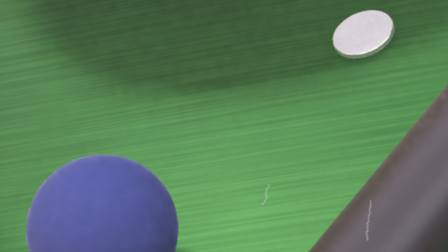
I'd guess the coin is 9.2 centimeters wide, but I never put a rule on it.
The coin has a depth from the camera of 50.2 centimeters.
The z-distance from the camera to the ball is 42.8 centimeters.
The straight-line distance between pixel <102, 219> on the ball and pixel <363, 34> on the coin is 10.9 centimeters.
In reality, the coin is 1.8 centimeters wide.
